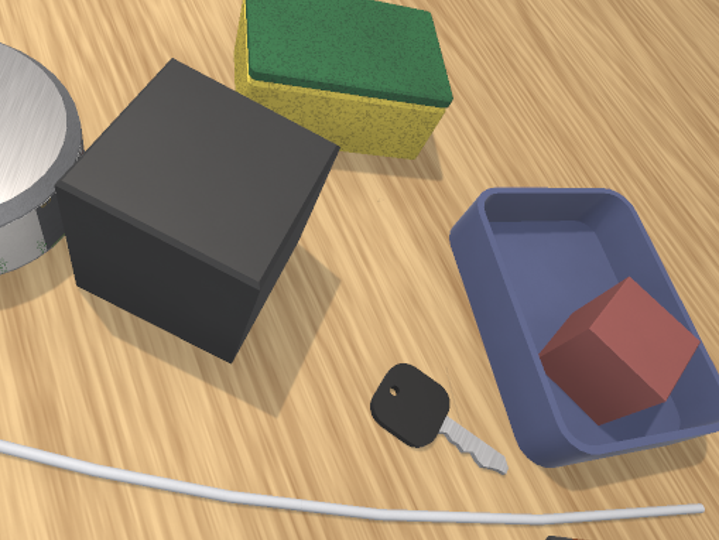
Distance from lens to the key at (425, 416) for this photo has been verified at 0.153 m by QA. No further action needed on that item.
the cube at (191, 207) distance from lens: 0.112 m
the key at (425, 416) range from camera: 0.153 m
